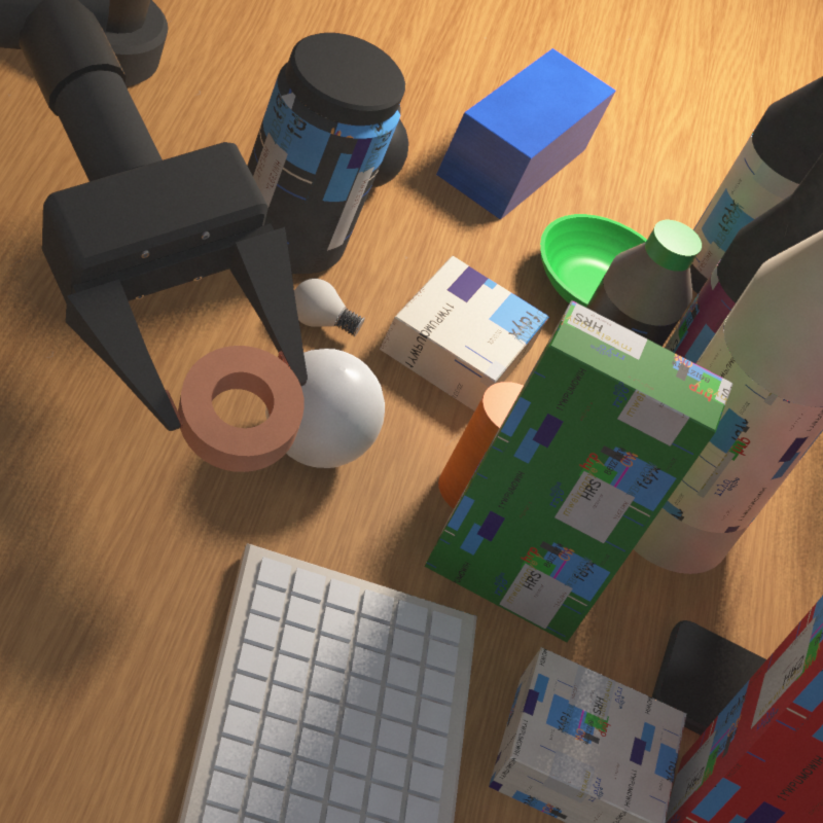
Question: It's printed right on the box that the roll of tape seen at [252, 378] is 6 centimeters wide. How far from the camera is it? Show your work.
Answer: Physical size ≈ 6.0 cm (as stated)
Endpoints: (180, 396), (300, 420)
Size in the image = √((300 - 180)² + (420 - 396)²) = 122 px
Focal length ≈ 1730 px
Distance from the camera = focal length · physical size / size in the image = 1730 · 6.0 / 122 = 85.1 cm
